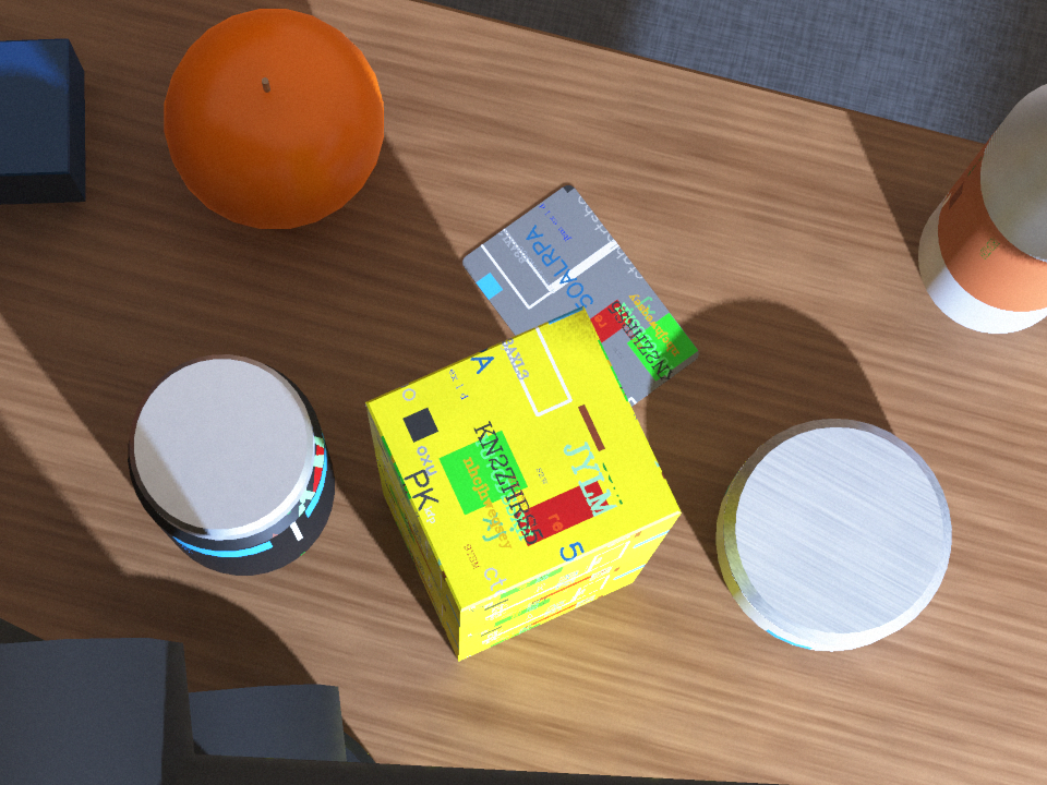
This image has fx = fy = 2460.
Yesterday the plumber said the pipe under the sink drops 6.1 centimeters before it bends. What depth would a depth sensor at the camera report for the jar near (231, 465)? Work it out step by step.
Physical span ≈ 6.8 cm
Edge pixels: (138, 496), (323, 435)
Apparent span = √((323 - 138)² + (496 - 435)²) = 195 px
Depth = focal length · physical span / apparent span = 2460 · 6.8 / 195 = 85.8 cm
